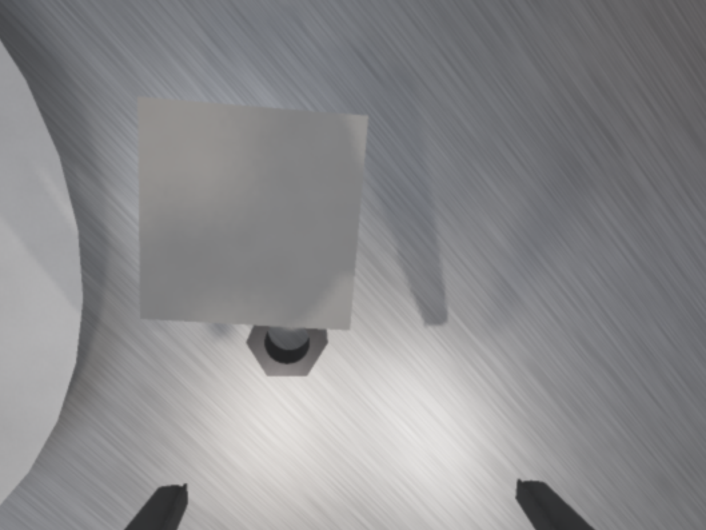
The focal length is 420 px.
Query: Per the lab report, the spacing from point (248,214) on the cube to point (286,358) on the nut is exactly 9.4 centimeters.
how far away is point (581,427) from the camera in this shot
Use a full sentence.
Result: The depth of point (581,427) is 23.7 centimeters.
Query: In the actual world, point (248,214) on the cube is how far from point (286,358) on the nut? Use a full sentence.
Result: Taking depth into account, point (248,214) on the cube and point (286,358) on the nut are 9.4 centimeters apart.
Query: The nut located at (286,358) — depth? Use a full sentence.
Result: The z-distance from the camera to the nut located at (286,358) is 20.2 centimeters.
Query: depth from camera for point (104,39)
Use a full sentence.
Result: The z-distance from the camera to point (104,39) is 17.8 centimeters.
